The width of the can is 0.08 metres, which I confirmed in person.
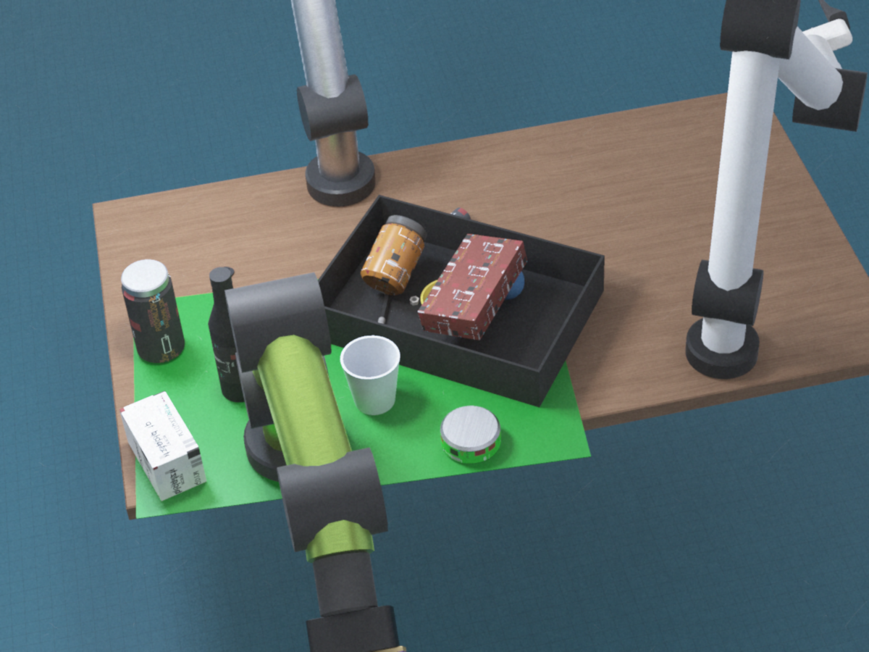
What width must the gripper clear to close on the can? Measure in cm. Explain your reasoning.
True size = 8.0 cm (given)
So the width is 8.0 cm.
